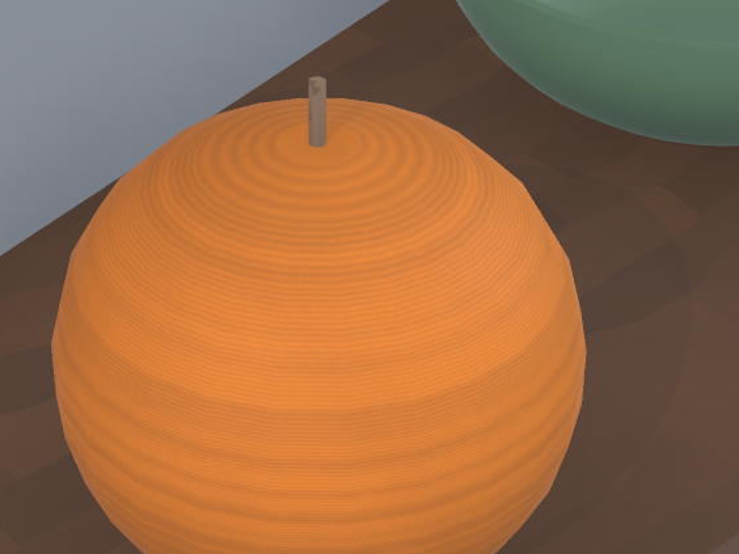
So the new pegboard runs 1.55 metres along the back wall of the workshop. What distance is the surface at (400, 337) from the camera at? 0.276 metres
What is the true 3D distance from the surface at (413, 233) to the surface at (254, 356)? 0.028 metres
